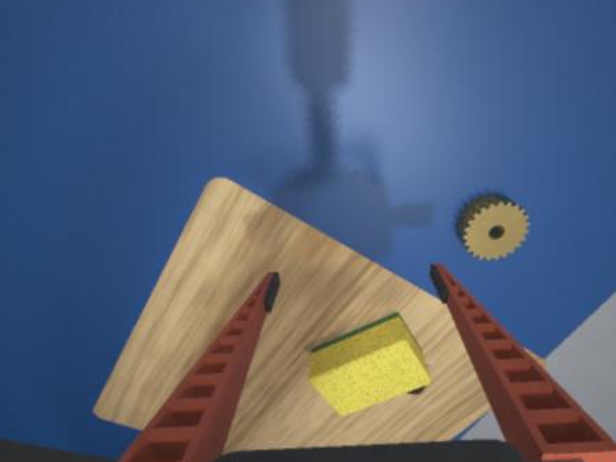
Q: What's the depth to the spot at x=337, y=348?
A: I'd estimate 31.2 cm.
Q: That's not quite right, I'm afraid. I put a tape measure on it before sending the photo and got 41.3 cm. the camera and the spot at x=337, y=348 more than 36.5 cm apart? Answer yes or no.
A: Yes
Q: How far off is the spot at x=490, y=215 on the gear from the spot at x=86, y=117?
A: It comes to 41.1 cm.
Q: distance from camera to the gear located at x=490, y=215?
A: That's 29.9 cm.
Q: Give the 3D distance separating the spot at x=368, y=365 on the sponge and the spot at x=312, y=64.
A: Straight line: 34.4 cm.
